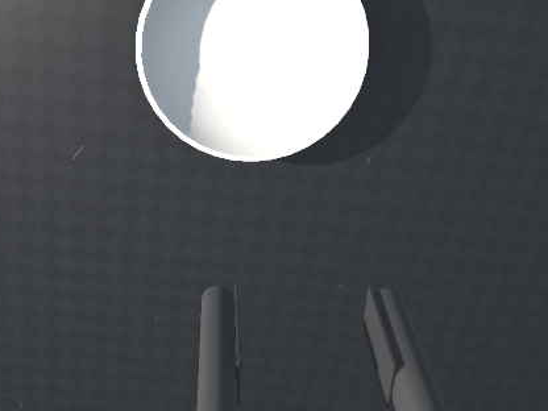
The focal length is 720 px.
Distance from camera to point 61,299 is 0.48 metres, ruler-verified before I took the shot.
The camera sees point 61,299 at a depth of 0.48 metres.
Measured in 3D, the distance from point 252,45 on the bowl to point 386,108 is 0.089 metres.
